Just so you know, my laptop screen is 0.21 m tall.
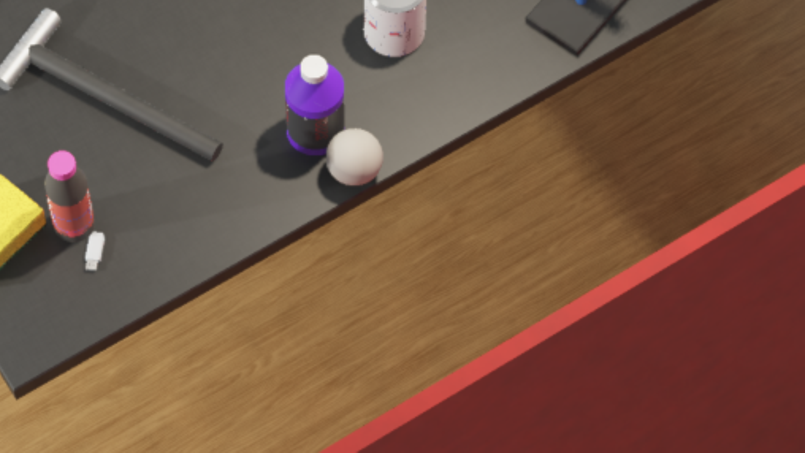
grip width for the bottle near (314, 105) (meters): 0.07
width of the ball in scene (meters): 0.06
